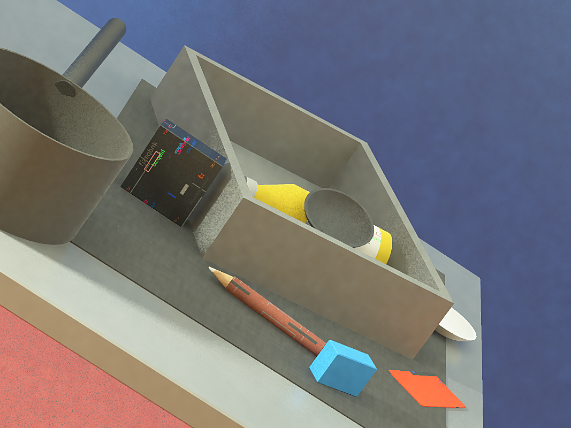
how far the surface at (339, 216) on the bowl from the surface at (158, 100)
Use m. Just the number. 0.29
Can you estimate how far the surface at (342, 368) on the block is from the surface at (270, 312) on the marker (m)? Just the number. 0.1
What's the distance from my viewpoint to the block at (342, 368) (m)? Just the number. 1.73
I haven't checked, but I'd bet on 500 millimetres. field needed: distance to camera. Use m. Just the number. 1.73
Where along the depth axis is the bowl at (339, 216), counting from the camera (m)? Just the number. 1.97
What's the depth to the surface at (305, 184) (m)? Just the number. 2.21
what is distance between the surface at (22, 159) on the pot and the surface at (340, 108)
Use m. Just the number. 2.79
